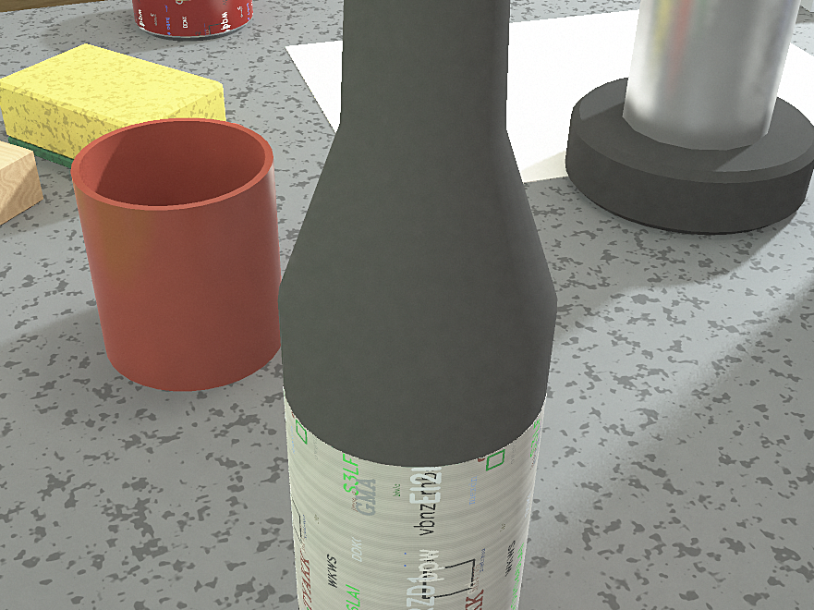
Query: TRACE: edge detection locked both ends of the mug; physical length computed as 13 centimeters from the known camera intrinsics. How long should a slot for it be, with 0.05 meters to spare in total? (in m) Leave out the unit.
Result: 0.18
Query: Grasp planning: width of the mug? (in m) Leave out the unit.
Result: 0.084
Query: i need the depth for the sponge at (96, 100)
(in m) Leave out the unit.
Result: 0.626
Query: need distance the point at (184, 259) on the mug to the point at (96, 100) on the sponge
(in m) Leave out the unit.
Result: 0.241
